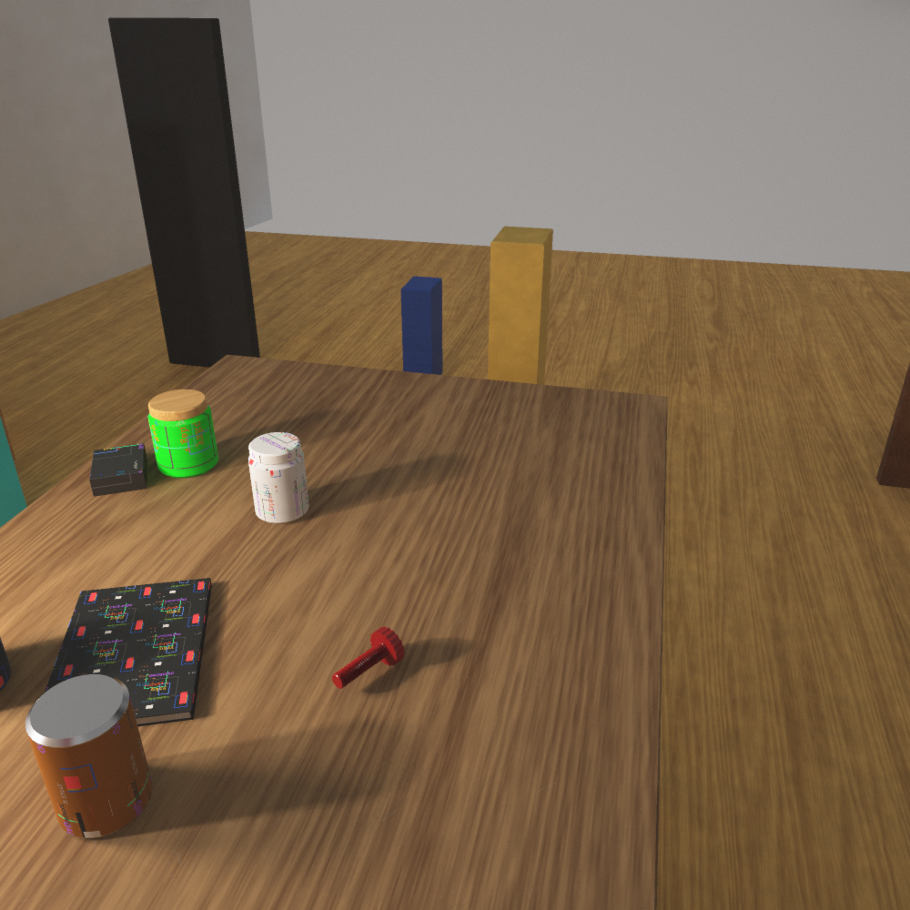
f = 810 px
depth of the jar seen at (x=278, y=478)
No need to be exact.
1 meter.

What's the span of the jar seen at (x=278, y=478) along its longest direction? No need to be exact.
0.12 meters.

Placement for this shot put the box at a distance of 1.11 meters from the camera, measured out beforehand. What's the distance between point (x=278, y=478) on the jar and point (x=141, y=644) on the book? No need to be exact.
0.26 meters.

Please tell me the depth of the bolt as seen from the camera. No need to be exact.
0.8 meters.

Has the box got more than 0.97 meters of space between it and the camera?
Yes.

